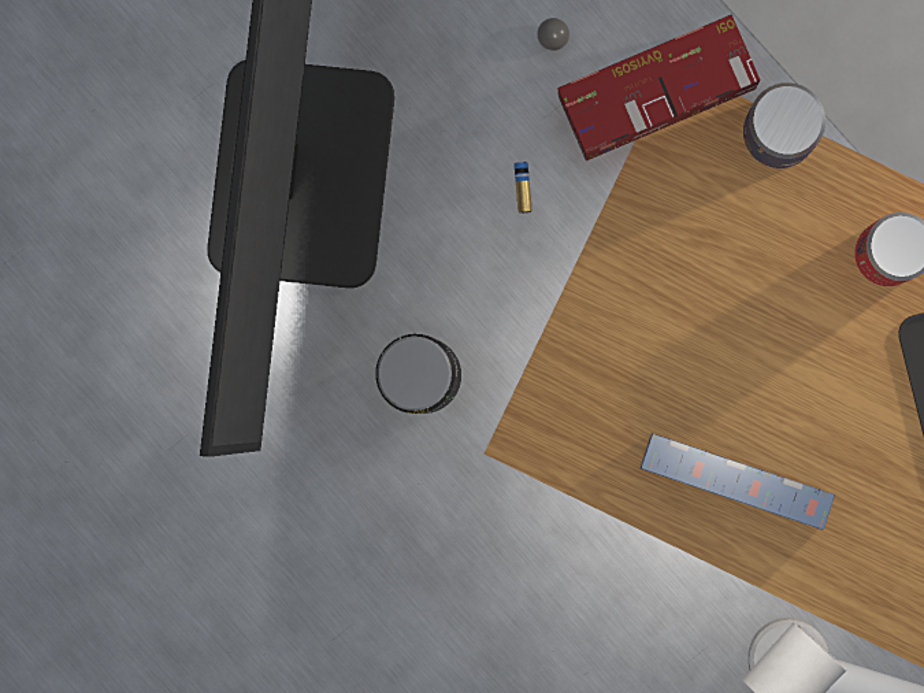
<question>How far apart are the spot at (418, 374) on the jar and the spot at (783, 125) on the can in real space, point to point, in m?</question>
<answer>0.43 metres</answer>
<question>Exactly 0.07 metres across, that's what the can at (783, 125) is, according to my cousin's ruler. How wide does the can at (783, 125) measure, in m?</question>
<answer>0.07 metres</answer>
